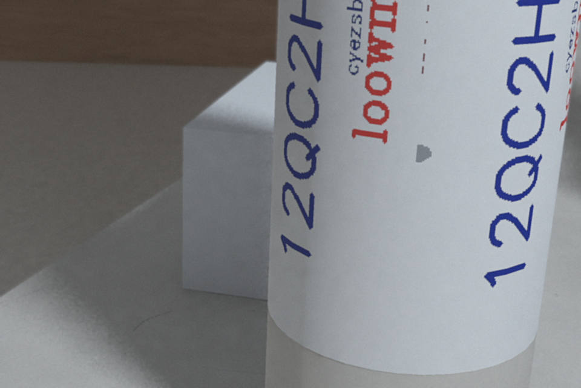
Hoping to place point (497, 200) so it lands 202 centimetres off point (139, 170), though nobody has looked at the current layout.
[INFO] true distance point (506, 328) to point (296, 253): 4 centimetres
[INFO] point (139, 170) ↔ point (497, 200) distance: 232 centimetres
